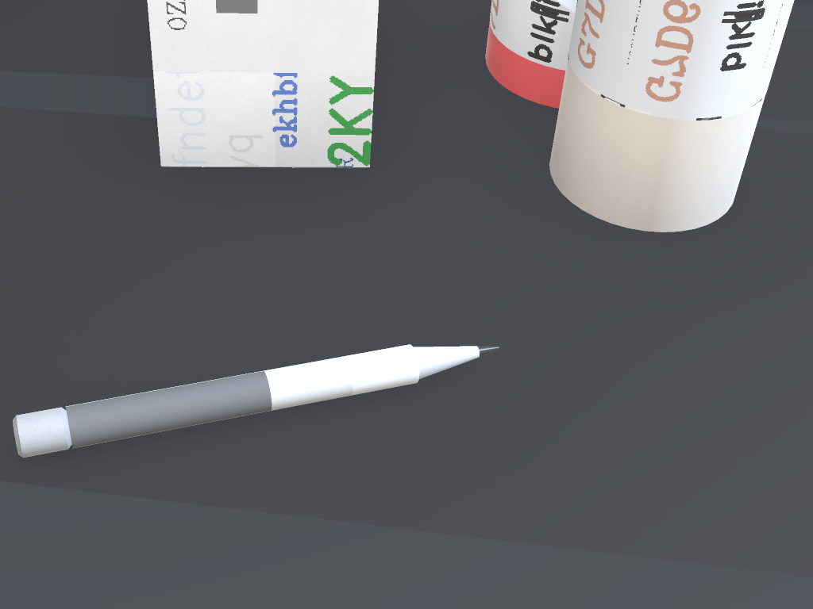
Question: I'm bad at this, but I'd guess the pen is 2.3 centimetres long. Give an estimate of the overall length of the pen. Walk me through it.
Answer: Distance ≈ 29.6 cm
Edge pixels: (15, 437), (499, 349)
Size in pixels = sqrt((499 - 15)^2 + (437 - 349)^2) = 492 px
Focal length ≈ 1210 px
True size = distance * size in pixels / focal length = 29.6 * 492 / 1210 = 12.0 cm
